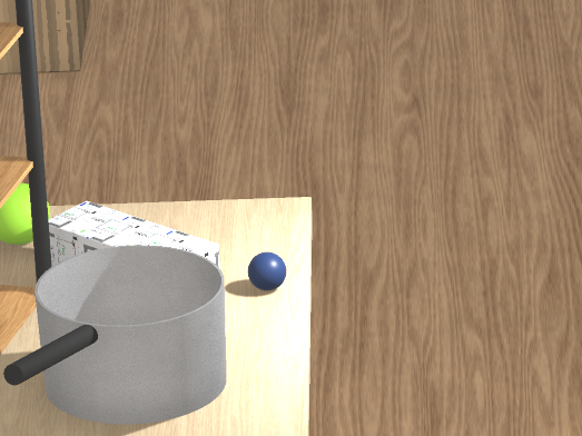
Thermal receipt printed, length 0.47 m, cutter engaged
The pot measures 0.19 m across.
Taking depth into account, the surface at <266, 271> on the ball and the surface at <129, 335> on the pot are 0.34 m apart.
